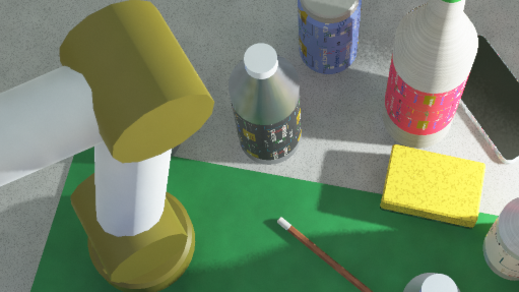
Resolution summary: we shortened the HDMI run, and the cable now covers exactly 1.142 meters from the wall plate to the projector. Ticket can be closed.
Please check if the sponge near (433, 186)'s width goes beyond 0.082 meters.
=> No.
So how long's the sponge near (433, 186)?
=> Approx. 0.098 meters.
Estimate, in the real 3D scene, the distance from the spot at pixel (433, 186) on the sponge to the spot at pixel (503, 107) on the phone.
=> Approx. 0.132 meters.
